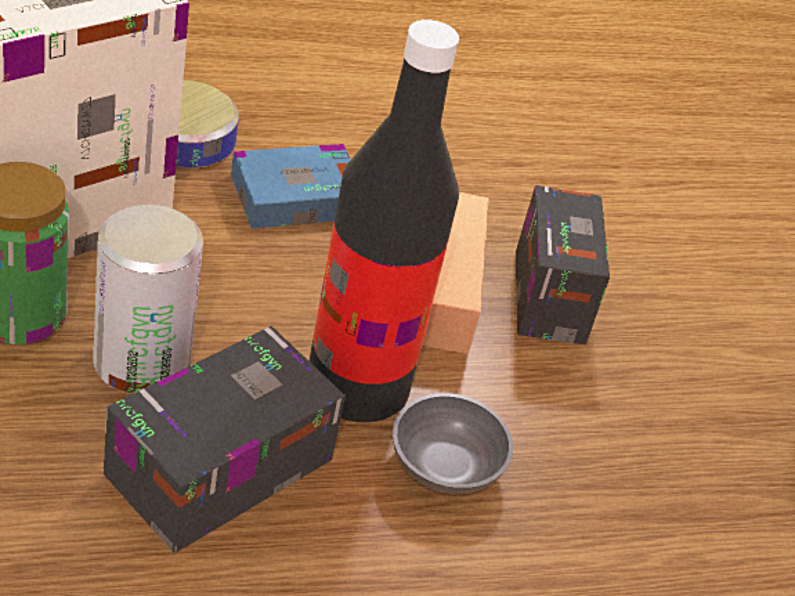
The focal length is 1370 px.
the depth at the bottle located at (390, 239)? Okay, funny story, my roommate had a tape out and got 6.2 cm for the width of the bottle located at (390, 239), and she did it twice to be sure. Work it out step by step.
Real span = 6.2 cm (your figure)
Endpoints: (337, 209), (449, 232)
Apparent span = √((449 - 337)² + (232 - 209)²) = 114 px
Depth = focal length · real span / apparent span = 1370 · 6.2 / 114 = 74.5 cm
